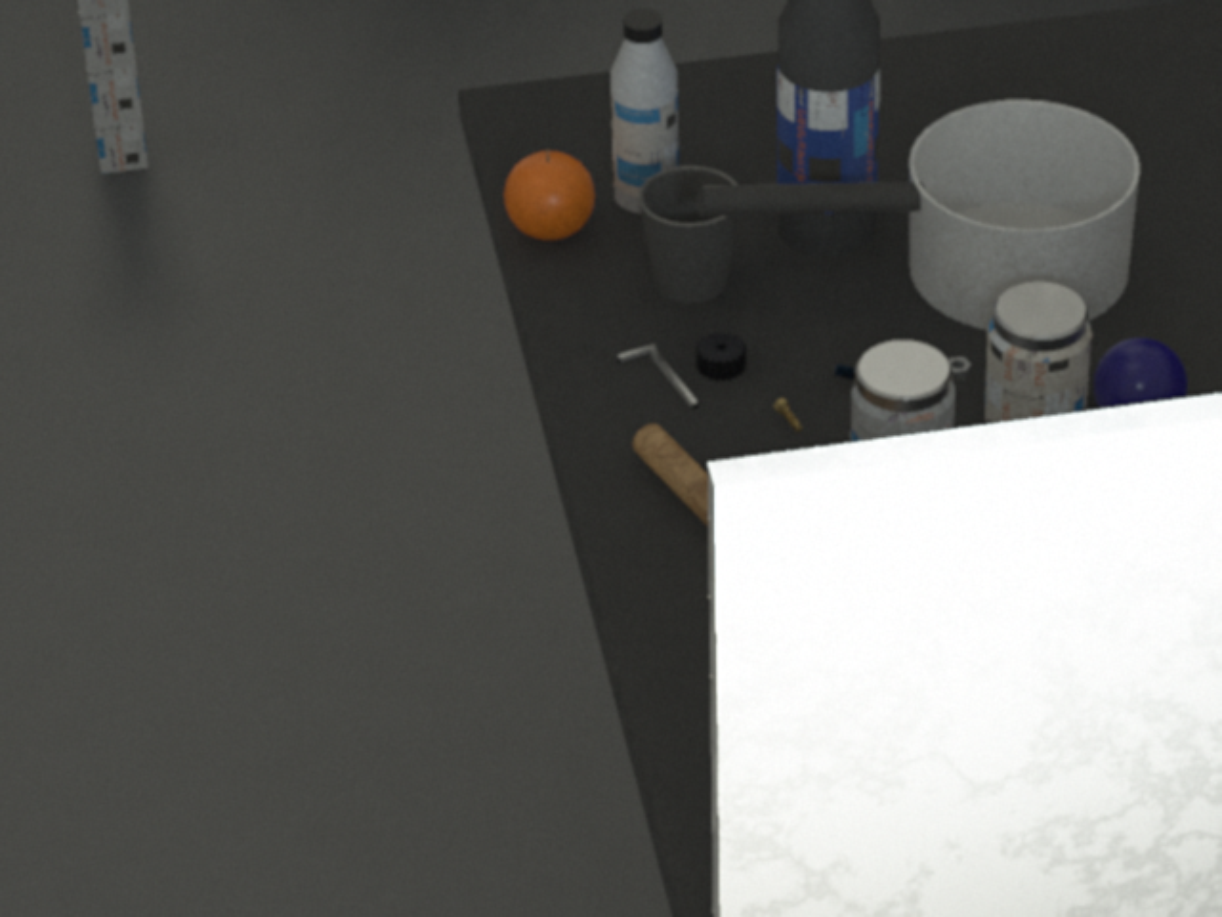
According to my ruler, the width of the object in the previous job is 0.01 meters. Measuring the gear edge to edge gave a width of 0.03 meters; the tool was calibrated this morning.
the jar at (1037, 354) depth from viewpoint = 2.33 meters
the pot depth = 2.56 meters
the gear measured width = 0.03 meters
